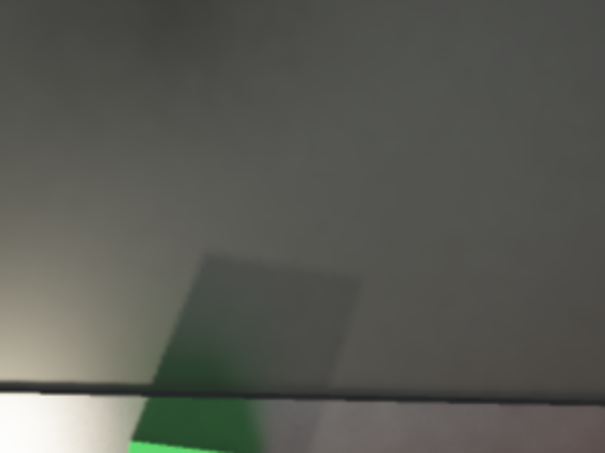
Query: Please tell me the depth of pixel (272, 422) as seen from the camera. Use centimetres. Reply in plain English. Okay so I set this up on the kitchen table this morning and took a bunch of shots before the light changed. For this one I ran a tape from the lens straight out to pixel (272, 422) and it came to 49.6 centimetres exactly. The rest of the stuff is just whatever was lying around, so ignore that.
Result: 49.6 centimeters, as you mentioned.
